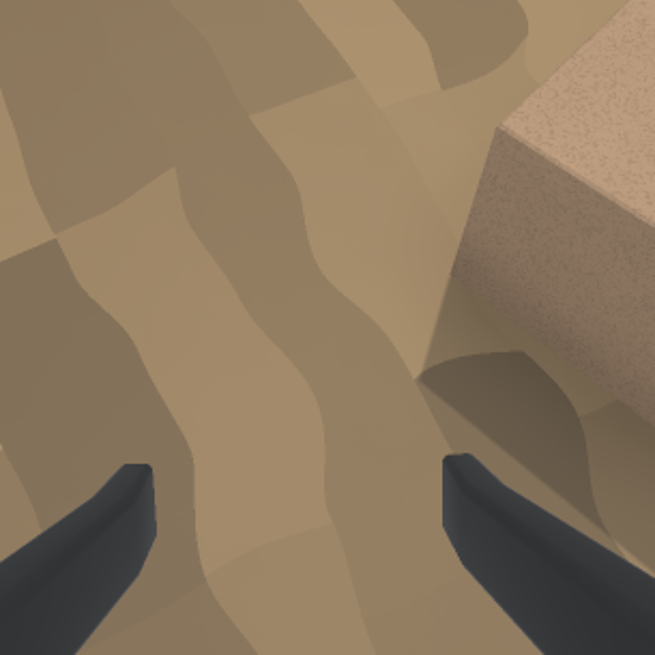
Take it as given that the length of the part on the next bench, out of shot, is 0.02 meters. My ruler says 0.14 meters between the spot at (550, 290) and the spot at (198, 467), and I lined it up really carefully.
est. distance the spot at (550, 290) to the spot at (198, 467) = 0.14 meters
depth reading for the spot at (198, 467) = 0.256 meters
